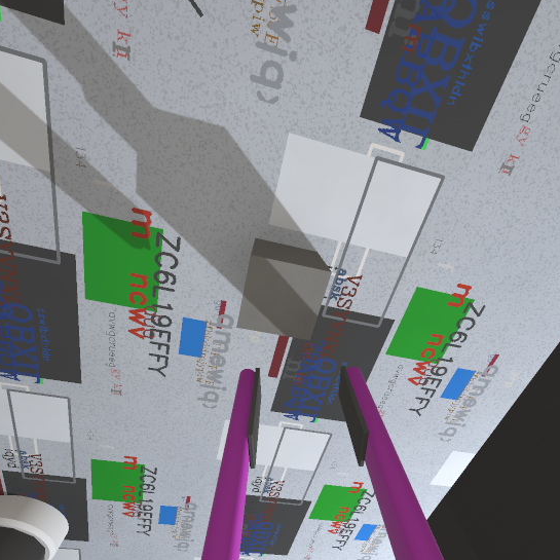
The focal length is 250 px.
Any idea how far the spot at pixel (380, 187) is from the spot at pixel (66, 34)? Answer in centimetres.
I'd say 18 cm.
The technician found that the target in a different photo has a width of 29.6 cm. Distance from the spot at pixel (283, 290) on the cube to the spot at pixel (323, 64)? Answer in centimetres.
They're about 12 cm apart.
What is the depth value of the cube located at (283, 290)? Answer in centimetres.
I'd say 12.9 cm.
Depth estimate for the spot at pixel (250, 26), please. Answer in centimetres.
Around 12.4 cm.
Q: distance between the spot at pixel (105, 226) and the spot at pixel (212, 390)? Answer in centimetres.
The distance is about 14.4 cm.
